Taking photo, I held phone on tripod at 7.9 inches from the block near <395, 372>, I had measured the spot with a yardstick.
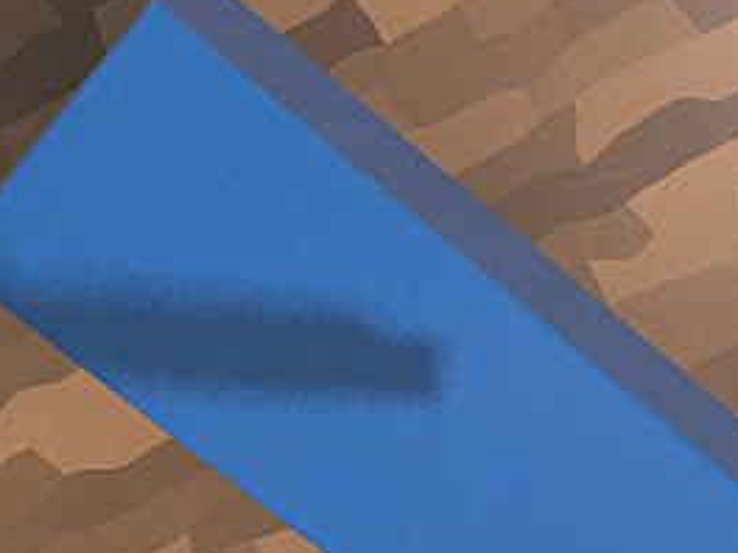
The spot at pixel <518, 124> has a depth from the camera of 9.2 inches.
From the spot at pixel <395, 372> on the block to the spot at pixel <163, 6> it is 2.2 inches.
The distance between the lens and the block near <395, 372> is 7.9 inches.
